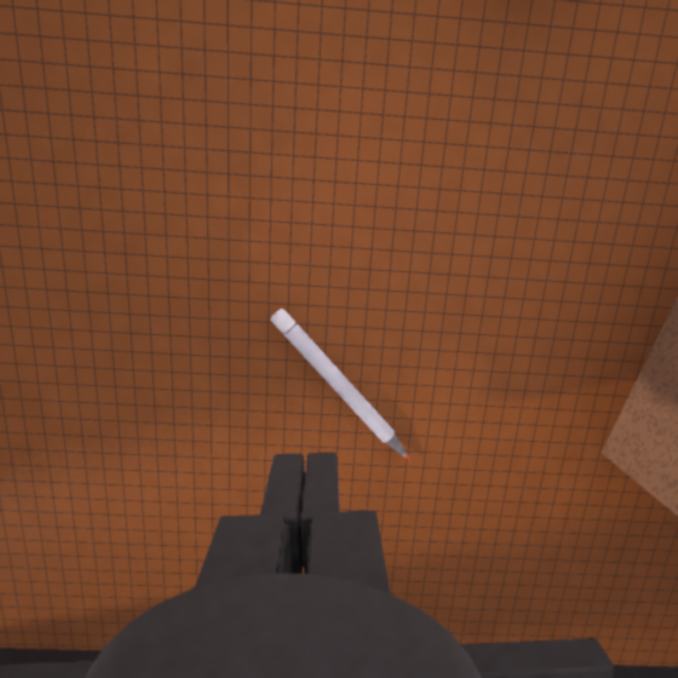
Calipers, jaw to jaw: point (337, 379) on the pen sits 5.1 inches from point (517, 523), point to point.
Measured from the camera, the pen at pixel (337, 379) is 7.5 inches away.
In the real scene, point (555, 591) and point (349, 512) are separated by 7.7 inches, point to point.
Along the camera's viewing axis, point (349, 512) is 4.5 inches out.
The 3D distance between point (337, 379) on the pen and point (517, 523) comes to 5.1 inches.
